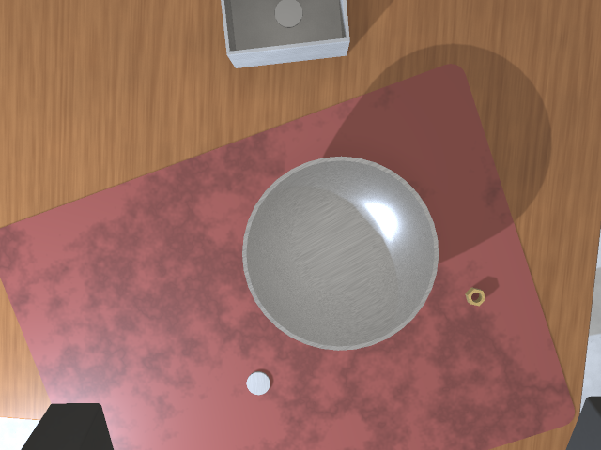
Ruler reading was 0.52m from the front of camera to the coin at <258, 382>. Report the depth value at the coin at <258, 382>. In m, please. 0.52 metres
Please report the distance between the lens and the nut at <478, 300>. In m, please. 0.502 metres
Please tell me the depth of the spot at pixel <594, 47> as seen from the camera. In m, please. 0.482 metres
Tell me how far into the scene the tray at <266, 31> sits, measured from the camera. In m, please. 0.488 metres
